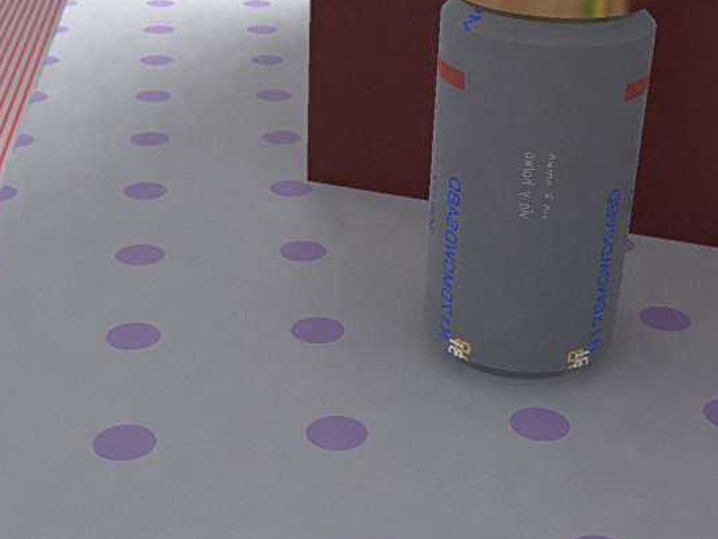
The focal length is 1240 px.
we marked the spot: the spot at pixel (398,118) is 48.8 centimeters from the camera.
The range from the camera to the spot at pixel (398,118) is 48.8 centimeters.
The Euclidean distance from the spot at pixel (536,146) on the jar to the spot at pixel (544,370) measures 7.2 centimeters.
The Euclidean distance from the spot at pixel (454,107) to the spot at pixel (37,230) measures 18.7 centimeters.
